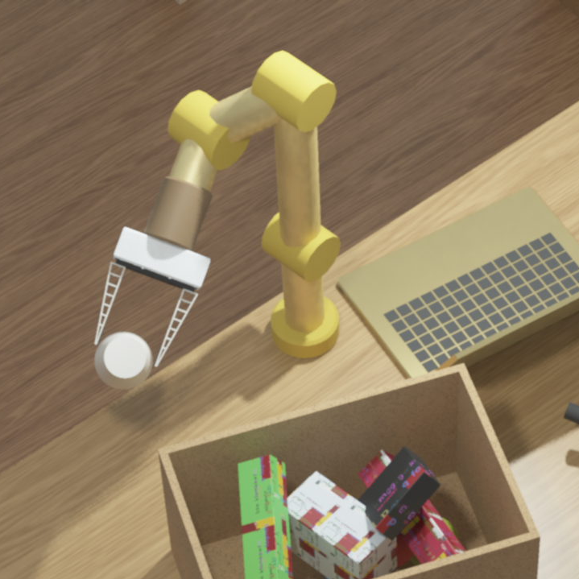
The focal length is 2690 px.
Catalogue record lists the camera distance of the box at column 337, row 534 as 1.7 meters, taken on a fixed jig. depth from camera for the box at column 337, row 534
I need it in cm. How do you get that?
Distance from the camera ≈ 170.0 cm, as given
Answer: 170.0 cm
